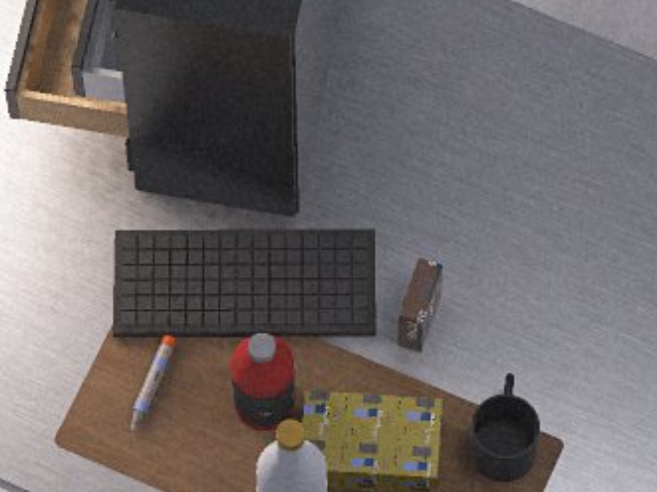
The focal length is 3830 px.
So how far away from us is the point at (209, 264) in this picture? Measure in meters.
4.4 metres
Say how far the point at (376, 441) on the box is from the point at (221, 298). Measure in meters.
0.3 metres
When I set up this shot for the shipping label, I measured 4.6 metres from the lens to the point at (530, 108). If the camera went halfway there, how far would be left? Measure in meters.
2.3 metres
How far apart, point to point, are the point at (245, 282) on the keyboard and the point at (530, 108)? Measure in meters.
0.4 metres
